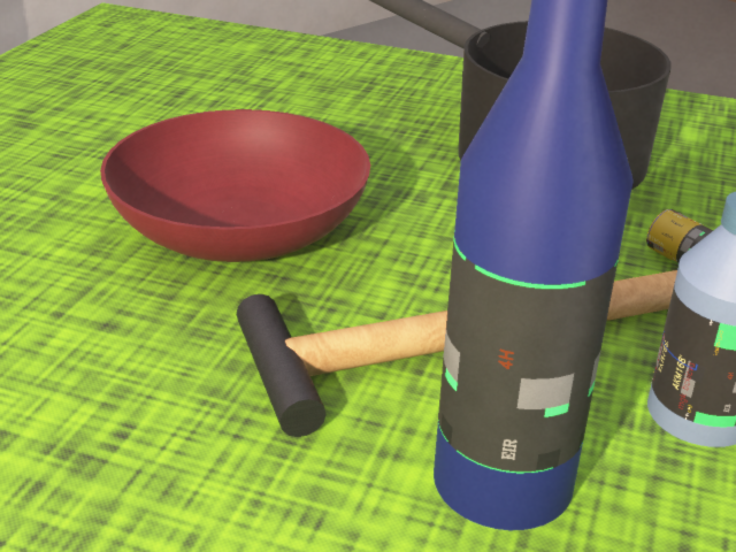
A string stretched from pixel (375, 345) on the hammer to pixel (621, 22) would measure 362 cm.
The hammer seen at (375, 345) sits 61 cm from the camera.
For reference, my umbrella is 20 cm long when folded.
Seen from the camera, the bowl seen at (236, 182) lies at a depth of 81 cm.
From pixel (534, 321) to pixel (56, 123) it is 61 cm.
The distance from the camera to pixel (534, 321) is 44 cm.
